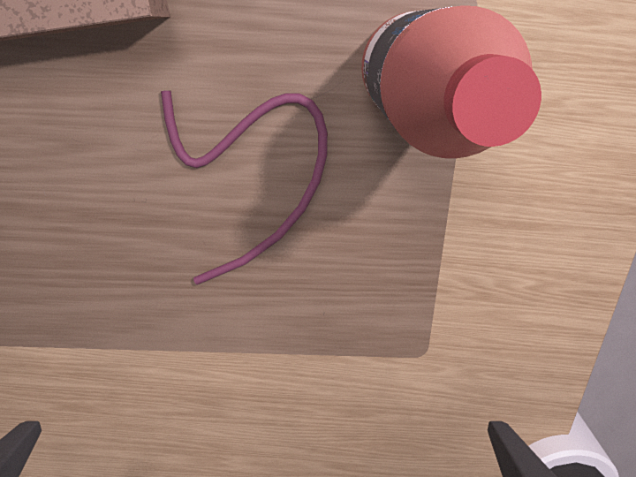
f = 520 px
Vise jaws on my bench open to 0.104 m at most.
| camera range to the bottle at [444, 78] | 0.193 m |
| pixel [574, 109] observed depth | 0.34 m |
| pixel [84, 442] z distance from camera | 0.443 m |
